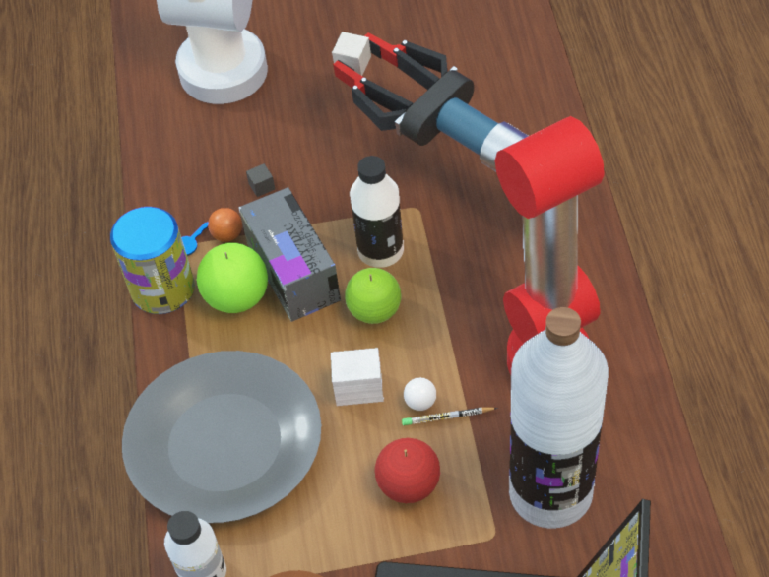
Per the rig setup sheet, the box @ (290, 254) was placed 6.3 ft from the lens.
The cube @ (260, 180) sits 6.8 ft from the camera.
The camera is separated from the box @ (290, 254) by 6.3 ft.
